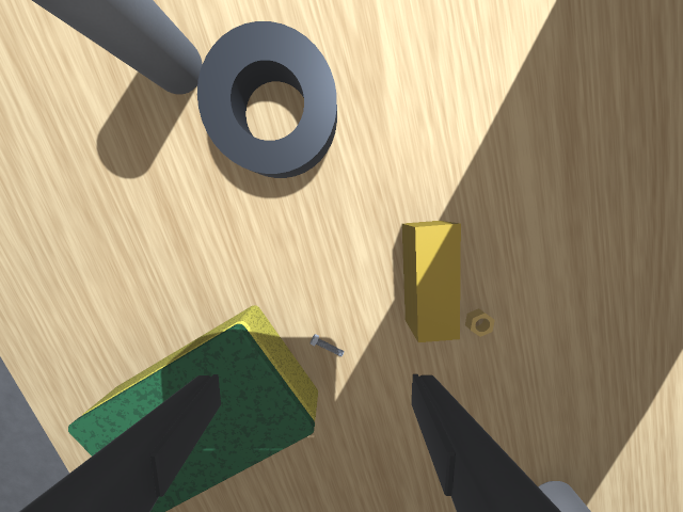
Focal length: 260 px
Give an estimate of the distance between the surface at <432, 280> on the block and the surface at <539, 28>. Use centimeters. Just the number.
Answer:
13.3
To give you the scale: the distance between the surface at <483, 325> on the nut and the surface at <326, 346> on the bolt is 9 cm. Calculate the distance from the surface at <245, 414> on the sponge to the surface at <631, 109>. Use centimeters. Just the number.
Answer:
24.1
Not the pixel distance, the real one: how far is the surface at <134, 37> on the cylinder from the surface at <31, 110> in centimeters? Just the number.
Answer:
8.8
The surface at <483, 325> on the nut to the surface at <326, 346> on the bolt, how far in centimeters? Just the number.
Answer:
9
